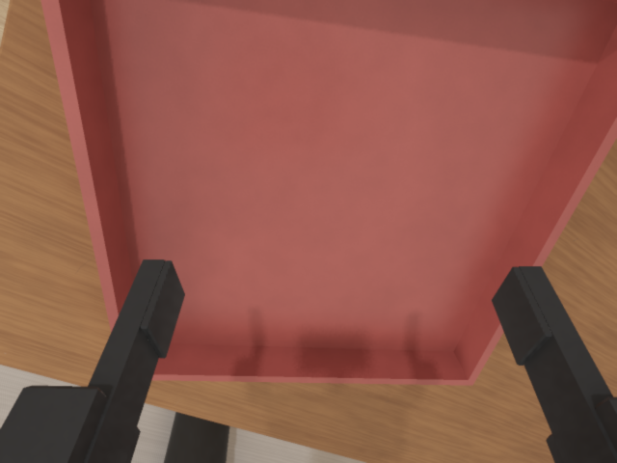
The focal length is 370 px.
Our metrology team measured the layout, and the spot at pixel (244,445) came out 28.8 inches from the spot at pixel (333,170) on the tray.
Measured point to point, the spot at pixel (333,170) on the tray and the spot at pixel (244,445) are 28.8 inches apart.
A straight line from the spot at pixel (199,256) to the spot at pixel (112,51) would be 6.5 inches long.
